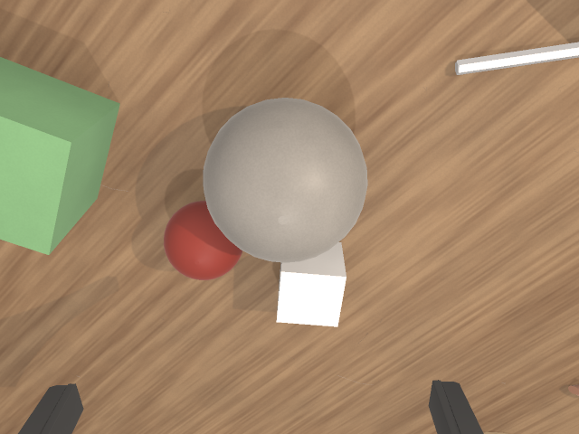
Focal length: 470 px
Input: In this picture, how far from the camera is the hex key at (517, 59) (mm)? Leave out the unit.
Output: 206
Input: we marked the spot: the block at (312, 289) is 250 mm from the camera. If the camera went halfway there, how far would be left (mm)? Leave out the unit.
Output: 125
